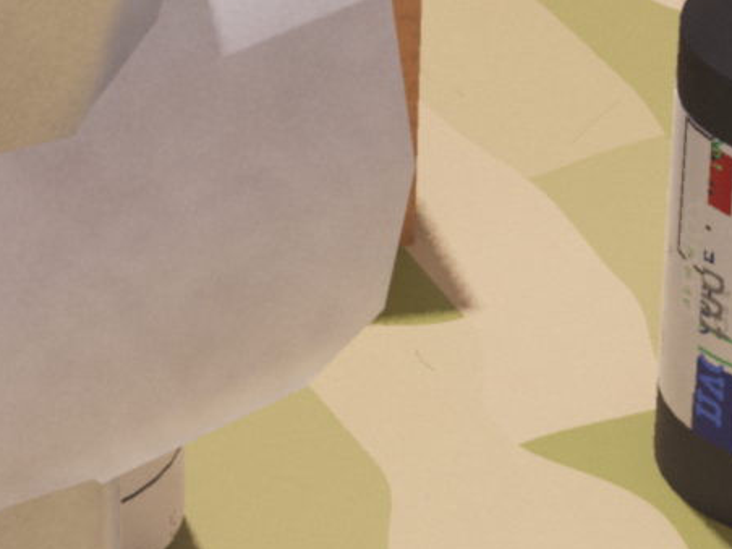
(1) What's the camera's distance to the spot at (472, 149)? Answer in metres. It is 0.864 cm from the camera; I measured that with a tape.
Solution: About 0.864 m, going by the photo. Is 0.864 cm a typo?
